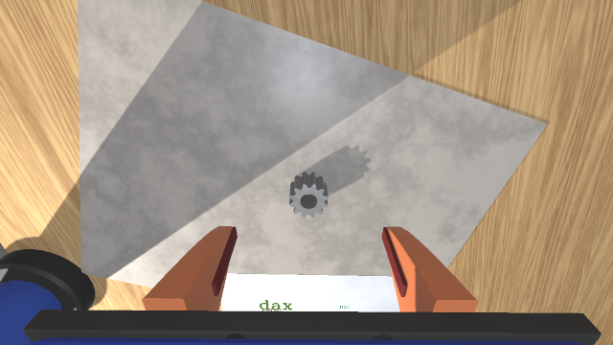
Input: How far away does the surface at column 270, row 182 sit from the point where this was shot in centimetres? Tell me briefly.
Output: Roughly 24 centimeters from the viewpoint.
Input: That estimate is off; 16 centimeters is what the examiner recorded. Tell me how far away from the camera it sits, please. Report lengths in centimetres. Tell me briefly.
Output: The answer is 16 centimeters.
